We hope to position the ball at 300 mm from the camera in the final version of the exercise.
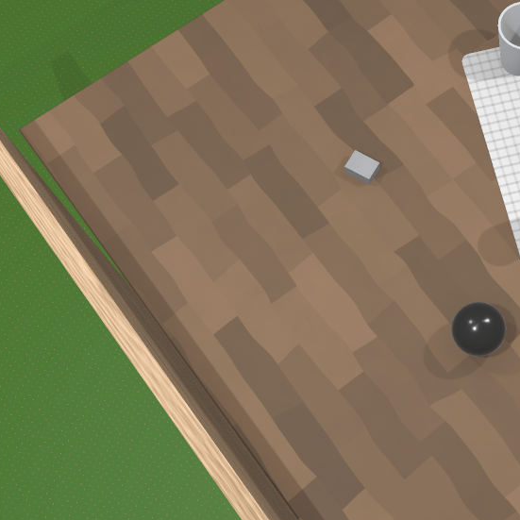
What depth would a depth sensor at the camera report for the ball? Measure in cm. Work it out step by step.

Real span: about 6.1 cm
Edges: (451, 329), (505, 329)
Span in pixels = 505 - 451 = 54 px
Focal length: about 1040 px
Distance from the camera = focal length * real span / span in pixels = 1040 * 6.1 / 54 = 117.5 cm
